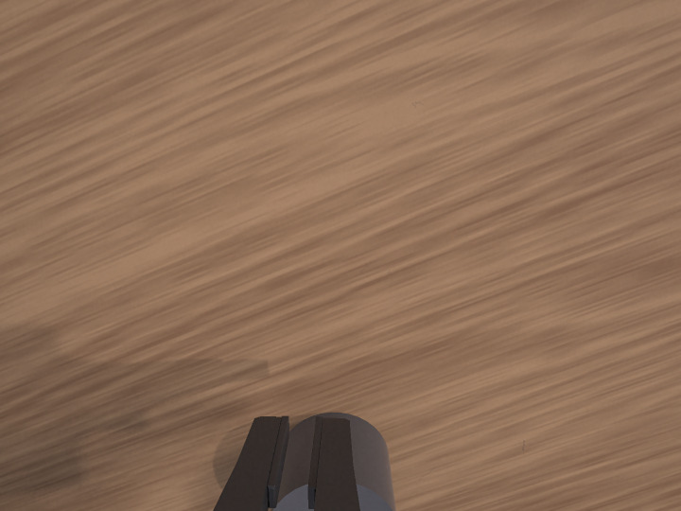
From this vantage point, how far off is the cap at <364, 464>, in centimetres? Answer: approx. 12.7 cm
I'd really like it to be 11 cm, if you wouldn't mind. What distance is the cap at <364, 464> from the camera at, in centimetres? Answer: approx. 12.7 cm
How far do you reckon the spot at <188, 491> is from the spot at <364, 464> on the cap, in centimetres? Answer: approx. 6 cm
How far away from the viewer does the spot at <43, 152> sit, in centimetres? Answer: approx. 12.3 cm
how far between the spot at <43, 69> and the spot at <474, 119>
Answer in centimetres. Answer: approx. 9.9 cm
